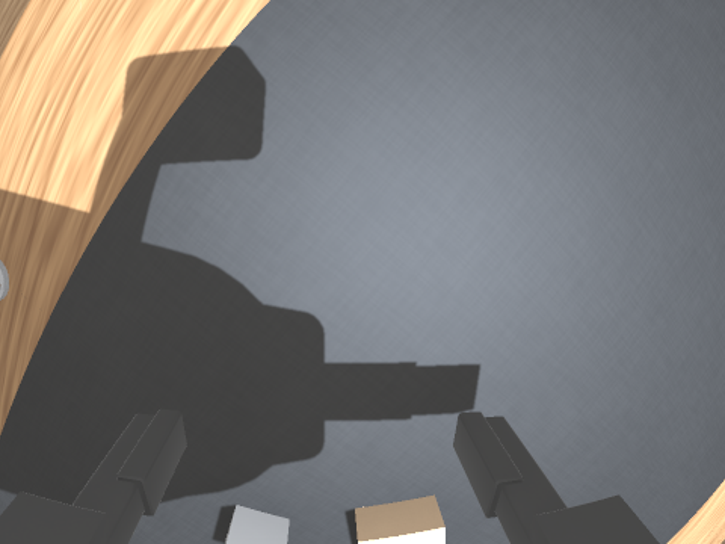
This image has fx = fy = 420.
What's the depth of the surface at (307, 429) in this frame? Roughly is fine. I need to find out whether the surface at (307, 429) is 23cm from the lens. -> about 14cm
